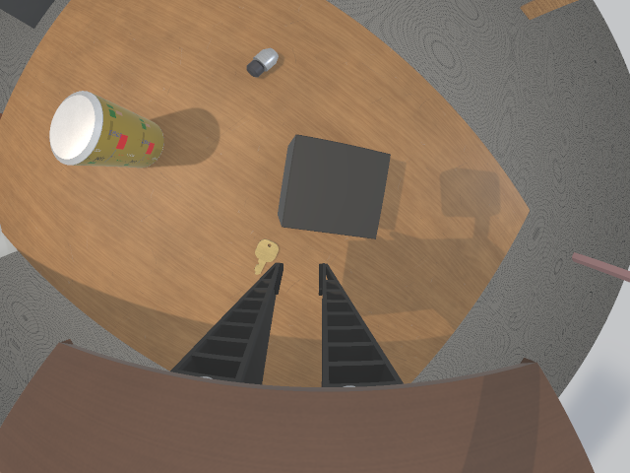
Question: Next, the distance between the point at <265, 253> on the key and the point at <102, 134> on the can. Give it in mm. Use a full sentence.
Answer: Between the point at <265, 253> on the key and the point at <102, 134> on the can, the distance is 204 mm.

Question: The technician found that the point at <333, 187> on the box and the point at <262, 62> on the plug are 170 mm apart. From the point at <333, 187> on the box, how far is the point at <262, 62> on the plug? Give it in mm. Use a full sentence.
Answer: The direct distance between the point at <333, 187> on the box and the point at <262, 62> on the plug works out to 170 mm.

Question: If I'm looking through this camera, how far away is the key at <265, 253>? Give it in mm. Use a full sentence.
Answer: Relative to the camera, the key at <265, 253> sits at a depth of 329 mm.

